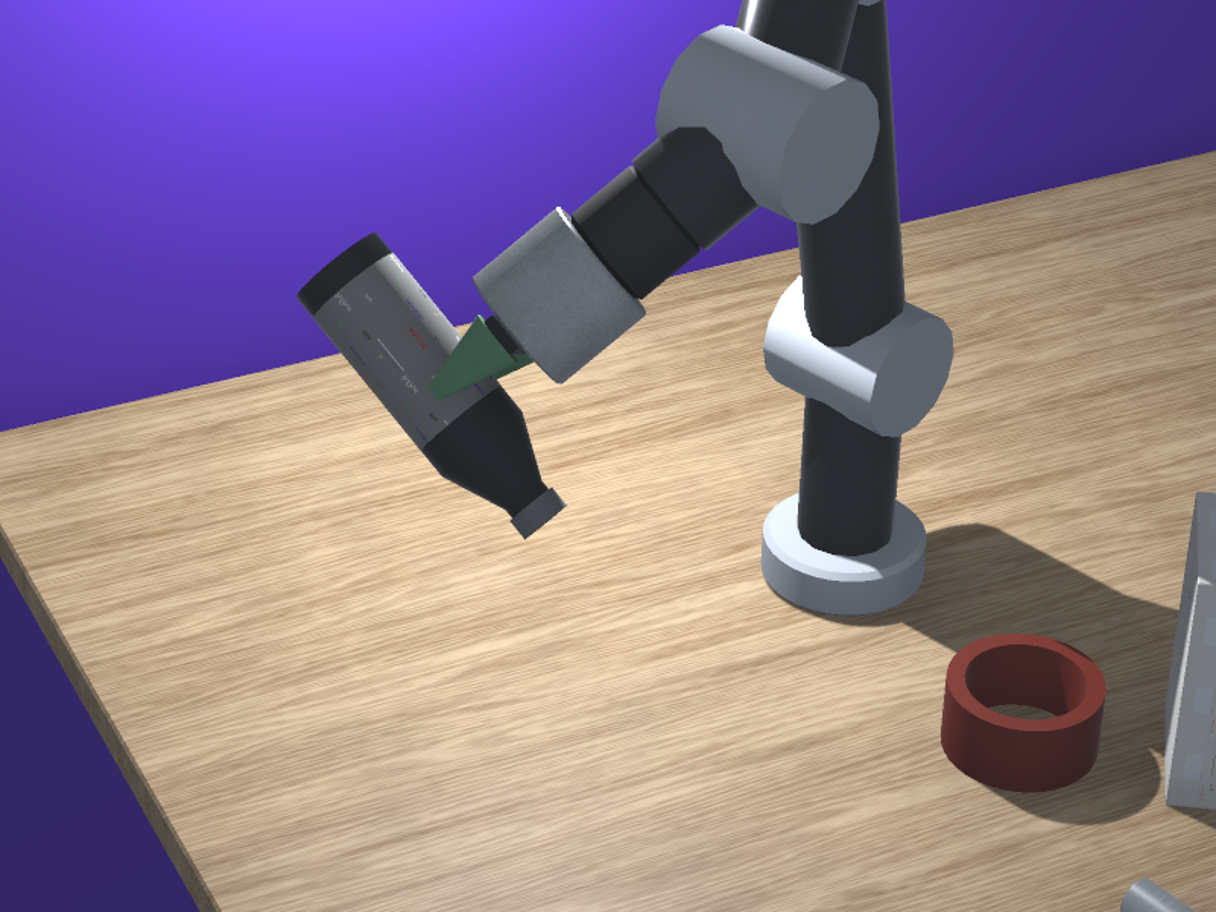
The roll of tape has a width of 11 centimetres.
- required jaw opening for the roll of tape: 11 centimetres.
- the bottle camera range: 210 centimetres.
